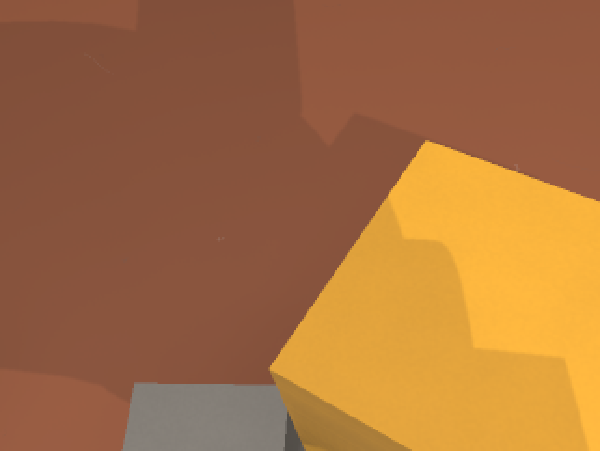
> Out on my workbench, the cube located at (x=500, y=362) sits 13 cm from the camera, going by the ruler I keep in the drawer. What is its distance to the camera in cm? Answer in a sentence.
The stated value is 13 cm.
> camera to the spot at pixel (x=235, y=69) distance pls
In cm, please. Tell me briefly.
27.1 cm from the camera.
